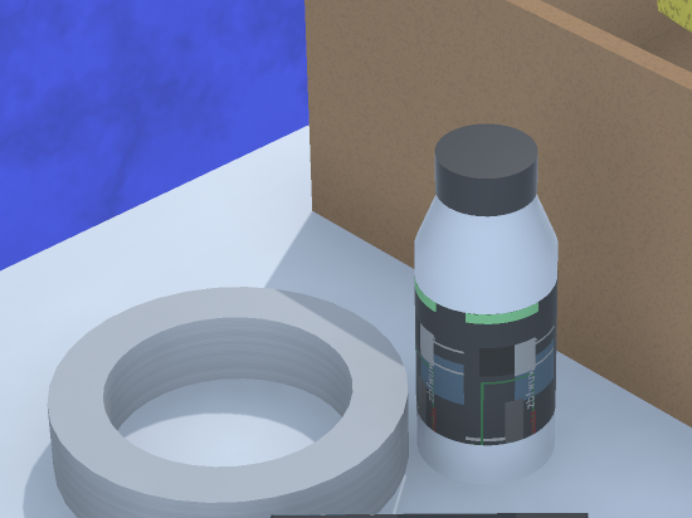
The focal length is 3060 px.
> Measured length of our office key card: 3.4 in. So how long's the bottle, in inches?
approximately 4.4 in
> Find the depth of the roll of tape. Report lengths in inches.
approximately 38.1 in
